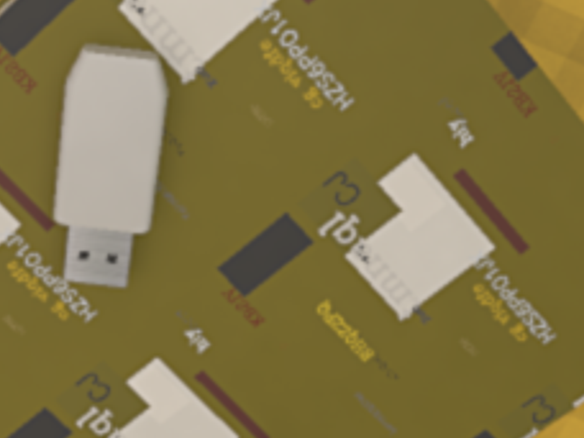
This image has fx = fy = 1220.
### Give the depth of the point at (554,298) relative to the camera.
Roughly 245 mm

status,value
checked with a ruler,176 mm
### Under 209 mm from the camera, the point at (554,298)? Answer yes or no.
Yes

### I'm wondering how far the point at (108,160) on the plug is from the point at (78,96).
Roughly 9 mm

